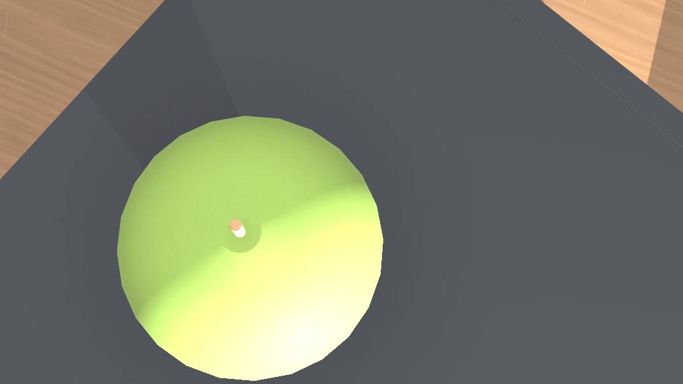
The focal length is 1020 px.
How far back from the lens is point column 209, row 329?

224 mm

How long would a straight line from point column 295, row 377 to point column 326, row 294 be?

56 mm

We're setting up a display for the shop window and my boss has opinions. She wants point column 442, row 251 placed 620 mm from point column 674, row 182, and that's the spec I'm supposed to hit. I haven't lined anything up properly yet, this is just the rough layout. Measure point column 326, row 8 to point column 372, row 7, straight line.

13 mm

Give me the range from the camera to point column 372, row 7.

292 mm

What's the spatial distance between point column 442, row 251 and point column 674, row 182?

67 mm

